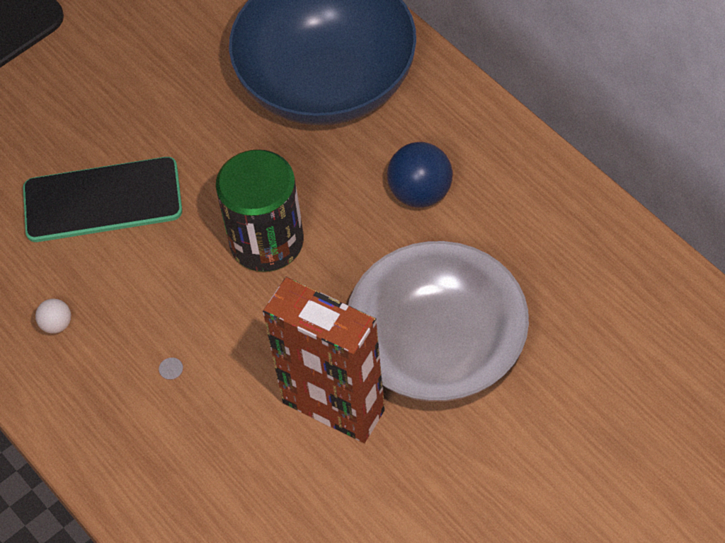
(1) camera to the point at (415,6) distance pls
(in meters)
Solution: Around 2.21 m.
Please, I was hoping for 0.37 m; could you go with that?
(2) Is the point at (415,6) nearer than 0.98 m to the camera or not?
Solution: Nope
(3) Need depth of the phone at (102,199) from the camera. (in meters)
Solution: 1.61 m.
